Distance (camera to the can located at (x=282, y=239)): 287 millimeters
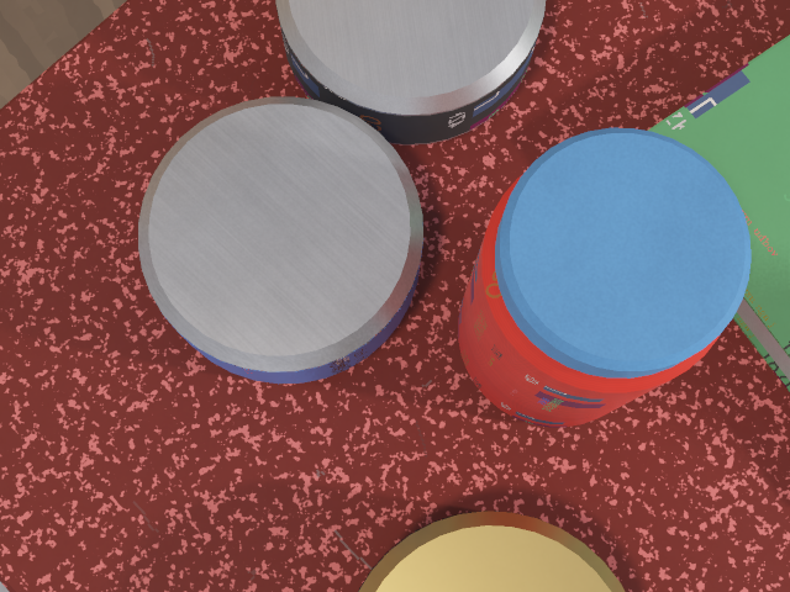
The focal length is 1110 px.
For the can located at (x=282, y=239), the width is 74 millimeters.
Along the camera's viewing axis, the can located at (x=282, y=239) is 287 millimeters out.
